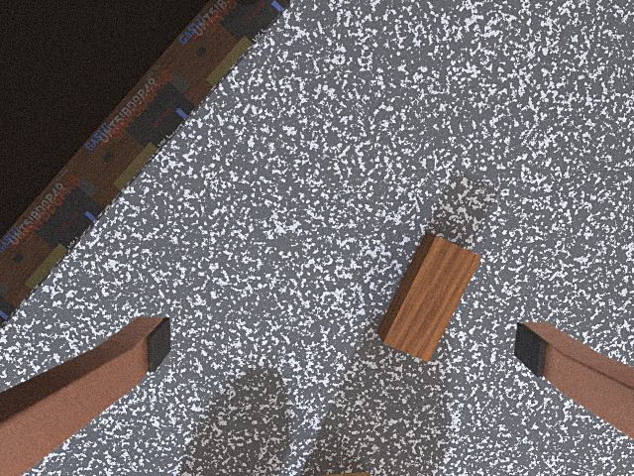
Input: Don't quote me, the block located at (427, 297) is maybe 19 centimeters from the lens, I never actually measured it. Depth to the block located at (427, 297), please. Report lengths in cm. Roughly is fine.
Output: About 21 centimeters
